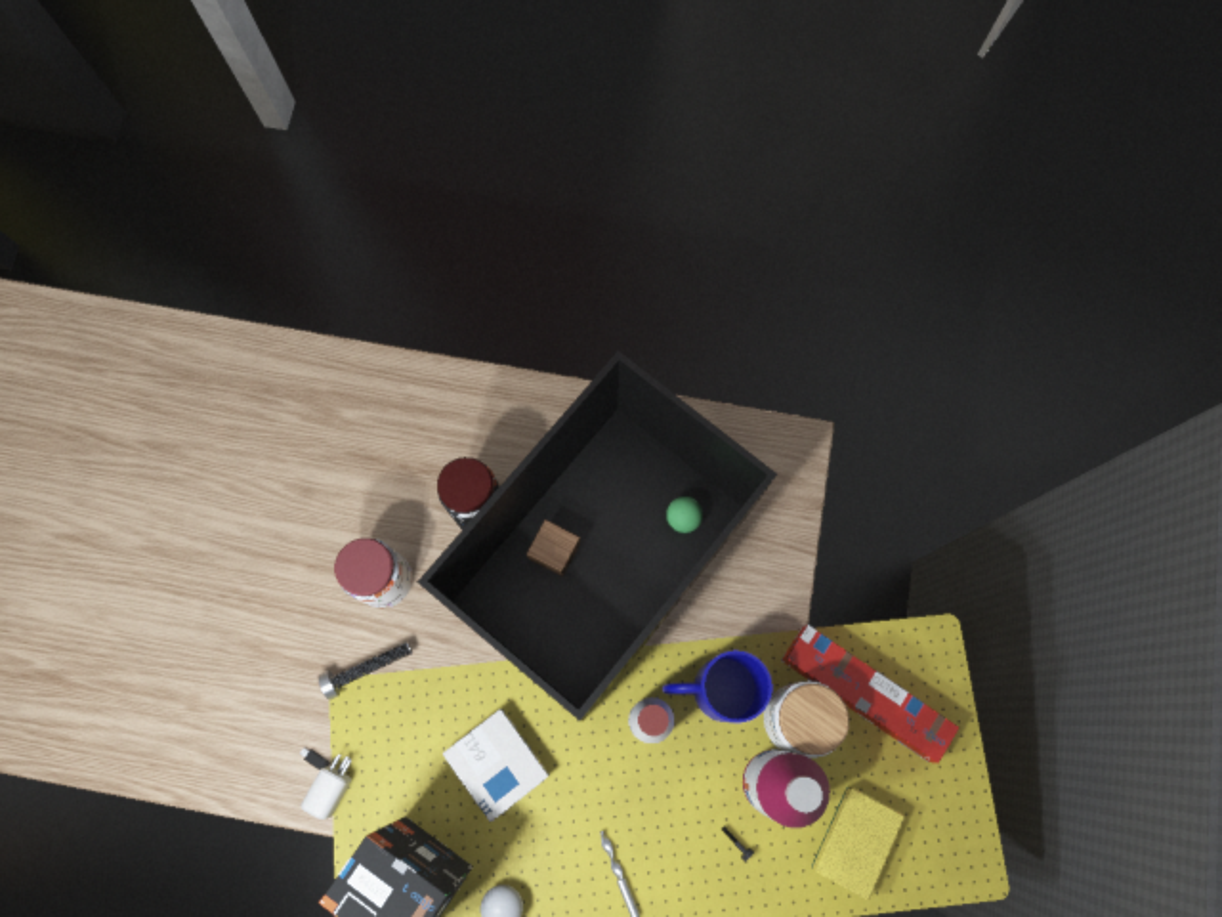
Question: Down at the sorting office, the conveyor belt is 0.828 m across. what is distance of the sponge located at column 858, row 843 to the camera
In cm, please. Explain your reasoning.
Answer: True size ≈ 6.5 cm
Edge pixels: (827, 829), (886, 855)
Size in pixels = √((886 - 827)² + (855 - 829)²) = 64 px
Focal length ≈ 1010 px
Distance = focal length × true size / size in pixels = 1010 × 6.5 / 64 = 102.6 cm
